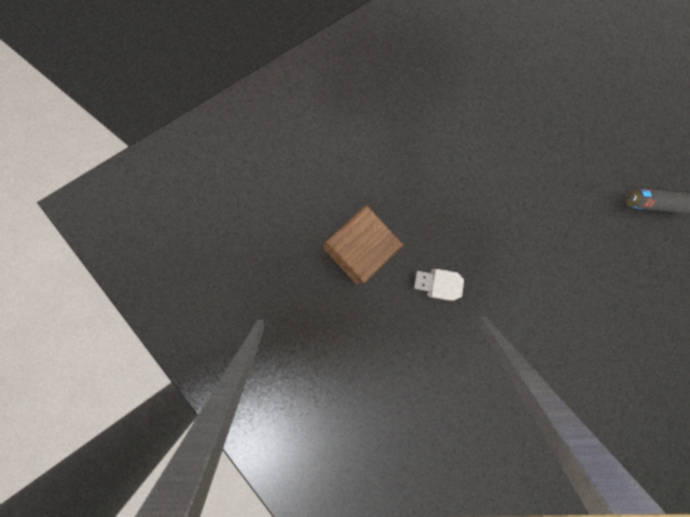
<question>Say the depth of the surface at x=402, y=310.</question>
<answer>234 mm</answer>
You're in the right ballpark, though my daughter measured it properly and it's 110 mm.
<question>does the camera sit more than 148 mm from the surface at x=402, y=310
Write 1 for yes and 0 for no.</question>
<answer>0</answer>
